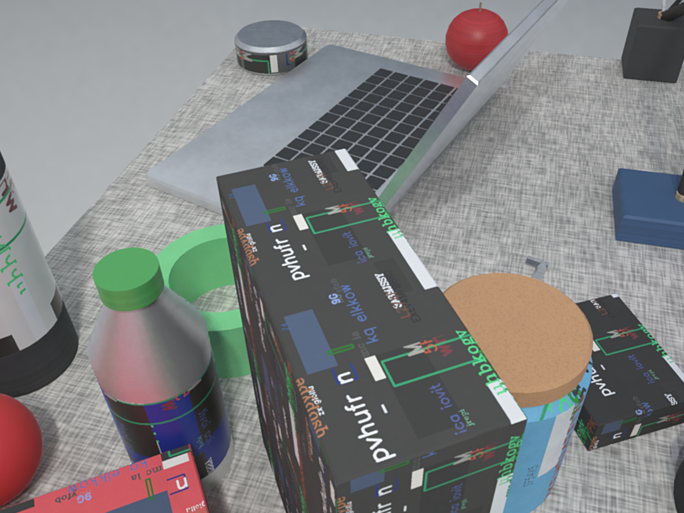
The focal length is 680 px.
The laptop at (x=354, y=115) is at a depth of 70 cm.
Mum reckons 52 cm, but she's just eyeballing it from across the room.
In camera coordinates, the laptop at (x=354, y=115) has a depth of 70 cm.
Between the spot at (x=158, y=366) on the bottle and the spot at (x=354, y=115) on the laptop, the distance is 43 cm.
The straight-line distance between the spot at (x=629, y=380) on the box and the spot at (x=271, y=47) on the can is 54 cm.
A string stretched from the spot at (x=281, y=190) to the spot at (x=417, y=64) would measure 58 cm.
